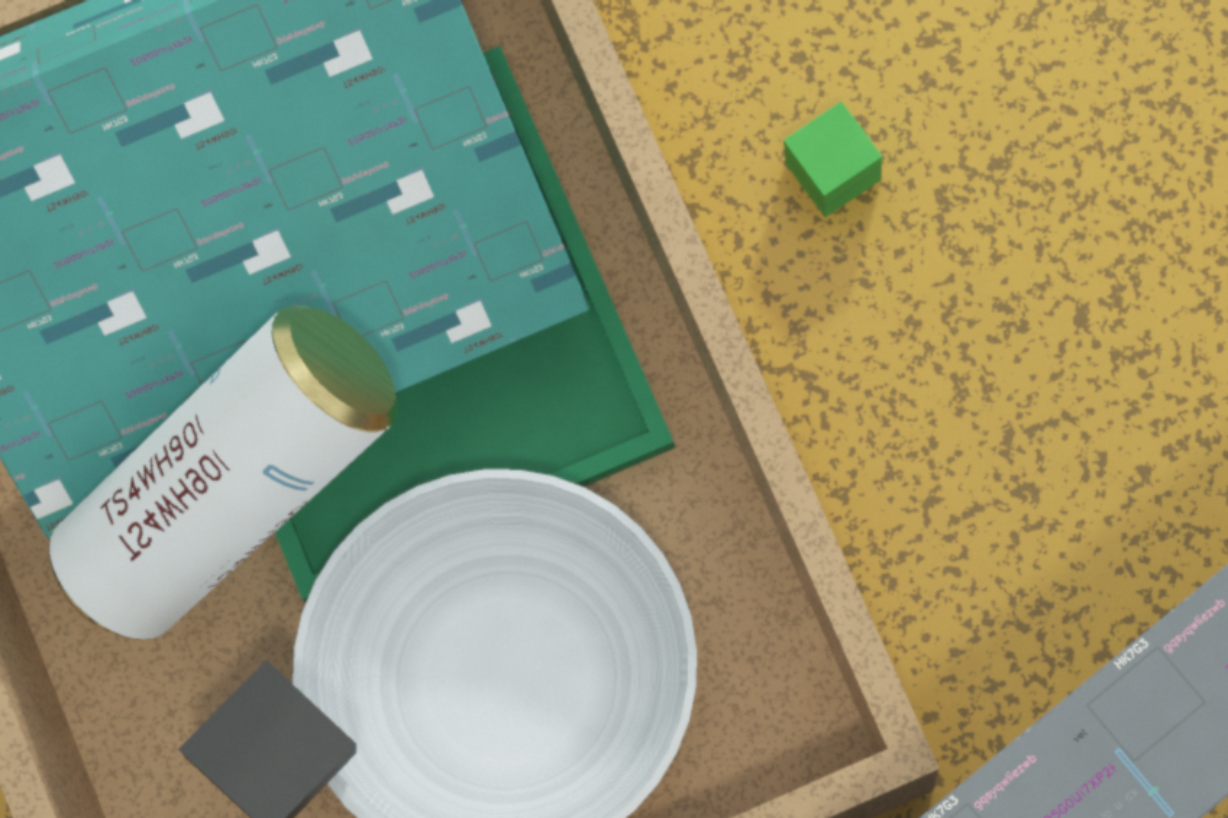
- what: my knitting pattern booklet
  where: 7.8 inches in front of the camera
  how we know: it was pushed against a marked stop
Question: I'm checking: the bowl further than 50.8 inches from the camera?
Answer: no

